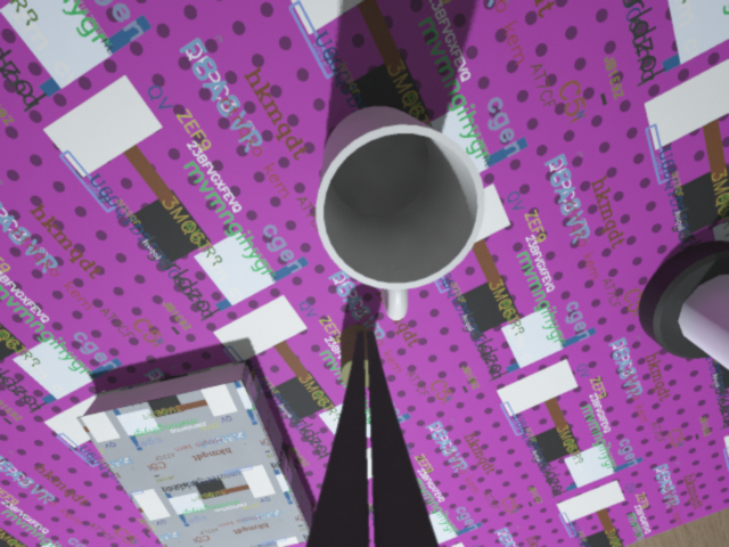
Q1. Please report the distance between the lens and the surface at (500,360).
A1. 34.2 centimetres

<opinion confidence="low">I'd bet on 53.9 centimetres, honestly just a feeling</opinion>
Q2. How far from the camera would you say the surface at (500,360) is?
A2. 34.2 centimetres

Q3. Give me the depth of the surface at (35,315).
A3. 30.1 centimetres

